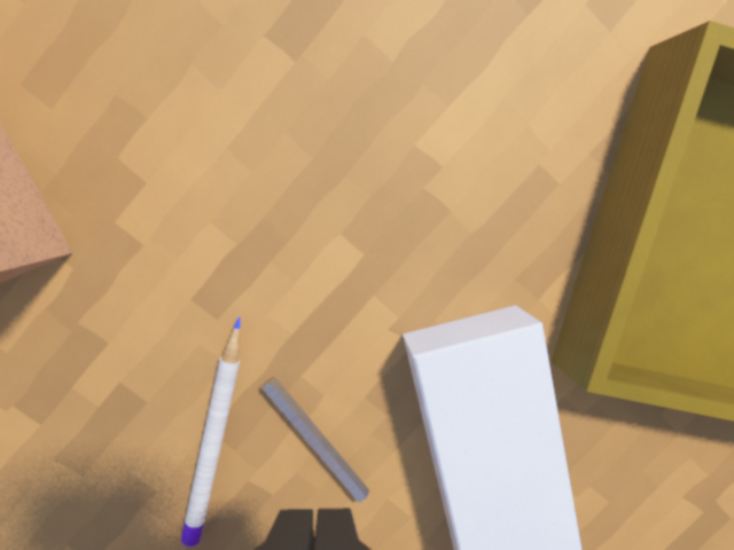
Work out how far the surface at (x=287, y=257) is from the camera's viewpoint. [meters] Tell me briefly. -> 0.216 m or so.
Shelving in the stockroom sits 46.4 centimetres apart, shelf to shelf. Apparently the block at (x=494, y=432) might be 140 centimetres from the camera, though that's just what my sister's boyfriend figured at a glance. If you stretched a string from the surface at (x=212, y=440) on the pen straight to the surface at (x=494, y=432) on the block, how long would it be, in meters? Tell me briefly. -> My estimate is 0.128 m.
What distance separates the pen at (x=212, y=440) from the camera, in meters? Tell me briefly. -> About 0.22 m.
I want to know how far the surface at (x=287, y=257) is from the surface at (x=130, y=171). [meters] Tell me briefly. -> approx 0.076 m
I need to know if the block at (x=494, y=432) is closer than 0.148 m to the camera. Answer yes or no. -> no
